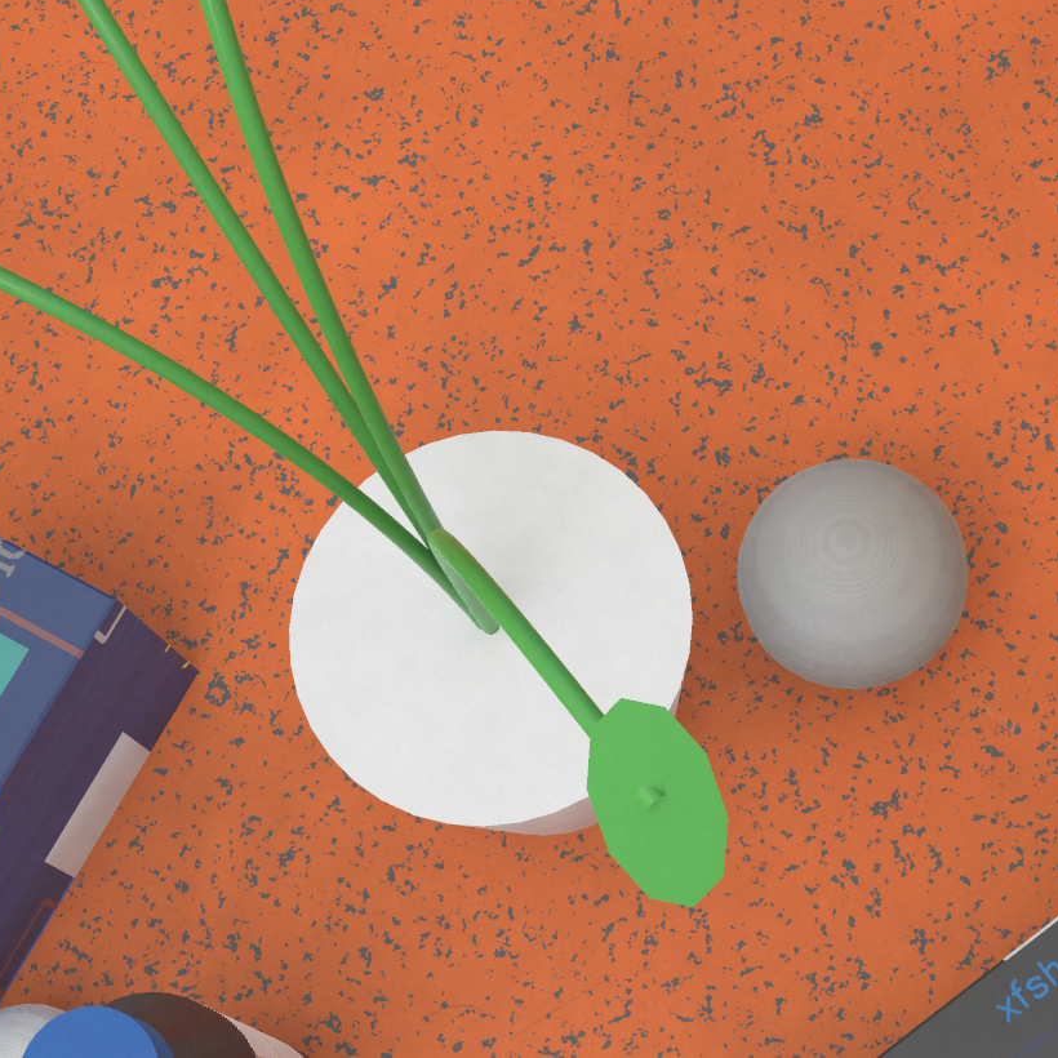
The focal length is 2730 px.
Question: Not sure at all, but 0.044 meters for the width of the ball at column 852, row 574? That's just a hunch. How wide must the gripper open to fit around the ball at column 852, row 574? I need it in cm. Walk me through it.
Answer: Depth ≈ 65.8 cm
Endpoints: (740, 591), (965, 556)
Apparent span = √((965 − 740)² + (591 − 556)²) = 228 px
Real span = depth × apparent span / focal length = 65.8 × 228 / 2730 = 5.5 cm
